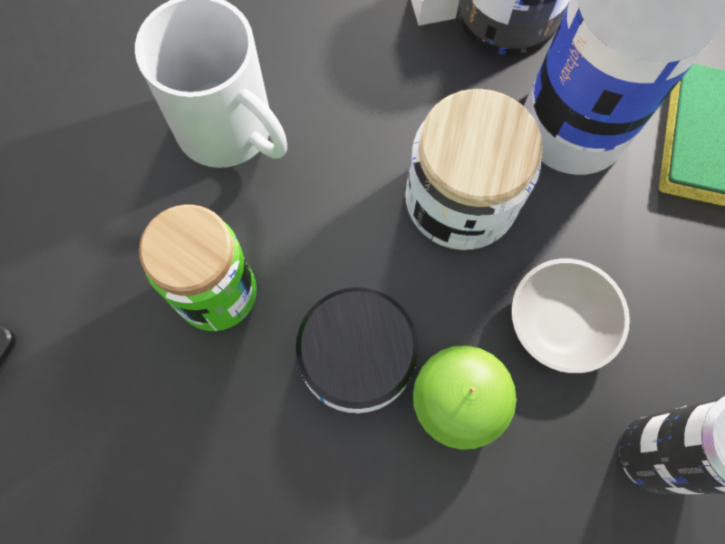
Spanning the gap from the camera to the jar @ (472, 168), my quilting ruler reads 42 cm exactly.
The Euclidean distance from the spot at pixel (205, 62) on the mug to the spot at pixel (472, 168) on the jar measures 21.3 cm.
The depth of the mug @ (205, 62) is 50.4 cm.
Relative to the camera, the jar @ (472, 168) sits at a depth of 42 cm.
